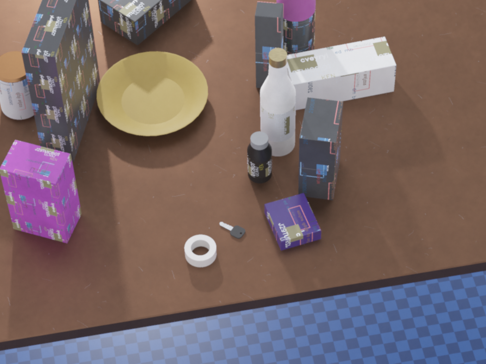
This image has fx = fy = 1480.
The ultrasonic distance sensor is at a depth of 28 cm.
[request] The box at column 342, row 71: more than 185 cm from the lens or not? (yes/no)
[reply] yes
